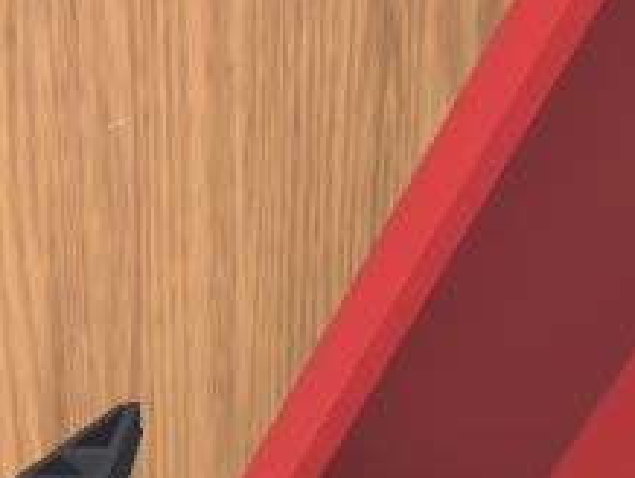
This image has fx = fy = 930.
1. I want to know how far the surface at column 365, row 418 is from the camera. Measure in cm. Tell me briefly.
About 27.5 centimeters from the camera.
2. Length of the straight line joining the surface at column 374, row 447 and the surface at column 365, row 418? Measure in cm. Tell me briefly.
Around 1 centimeter.
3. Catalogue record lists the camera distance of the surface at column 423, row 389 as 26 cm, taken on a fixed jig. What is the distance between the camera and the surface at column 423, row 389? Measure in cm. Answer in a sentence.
It's 26 centimeters away.
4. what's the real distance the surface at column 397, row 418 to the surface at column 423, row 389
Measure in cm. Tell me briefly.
Straight line: 1.1 centimeters.
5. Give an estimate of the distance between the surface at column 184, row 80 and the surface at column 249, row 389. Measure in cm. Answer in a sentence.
It comes to 8.8 centimeters.
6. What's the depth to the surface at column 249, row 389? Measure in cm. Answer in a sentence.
The depth is 26.2 centimeters.
